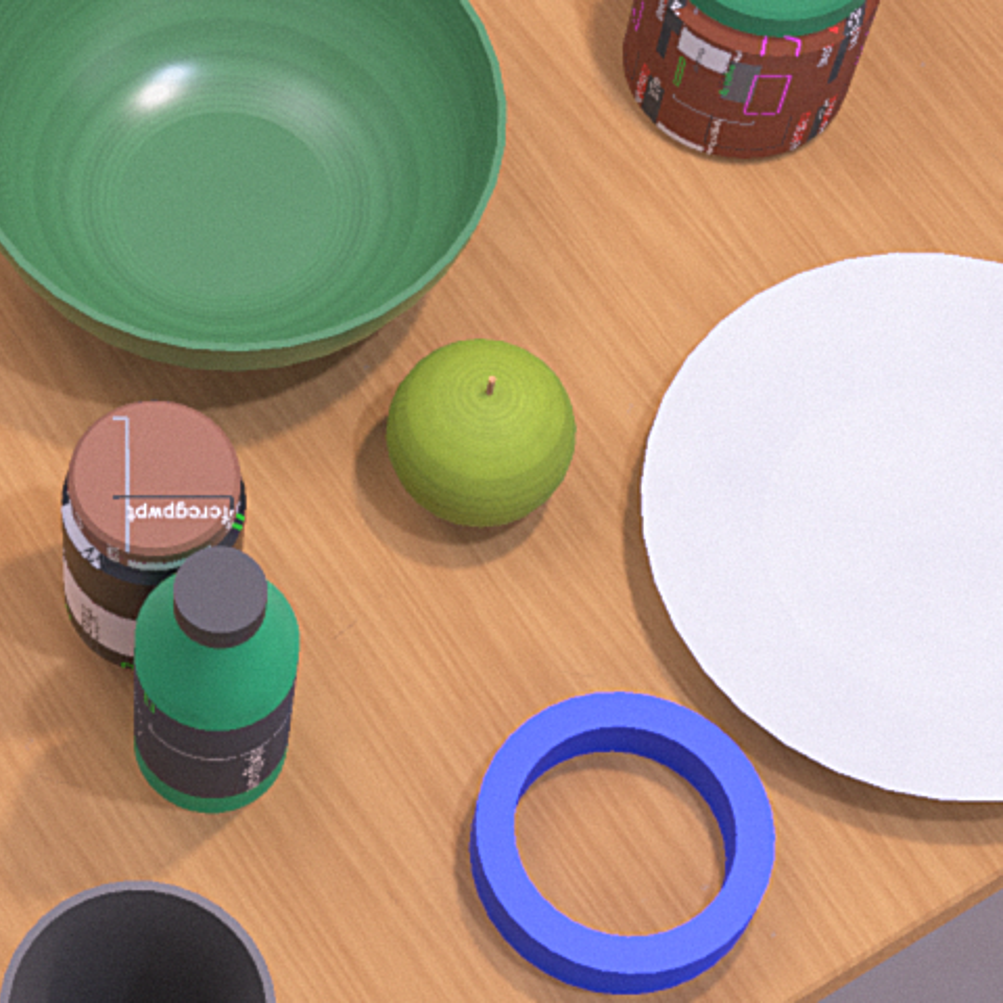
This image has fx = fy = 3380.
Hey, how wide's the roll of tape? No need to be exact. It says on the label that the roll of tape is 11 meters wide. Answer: I think there's been a mix-up: it looks like 0.1 meters, not 11 meters.
